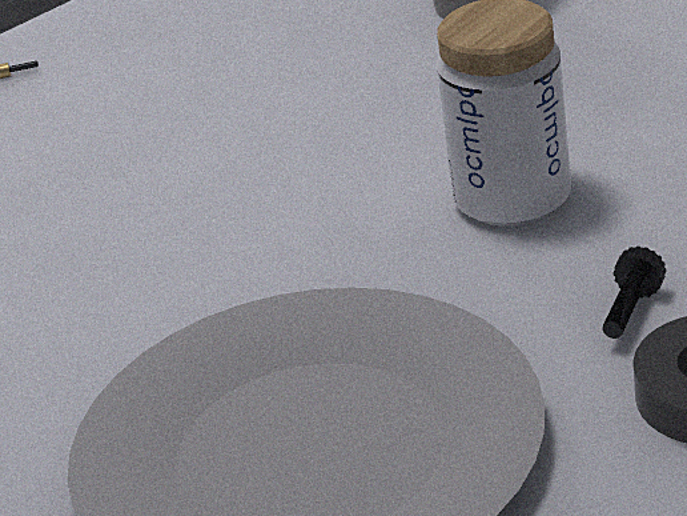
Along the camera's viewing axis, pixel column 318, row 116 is 1.076 m out.
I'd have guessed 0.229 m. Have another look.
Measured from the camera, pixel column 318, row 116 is 1.076 m away.
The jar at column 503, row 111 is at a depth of 0.909 m.
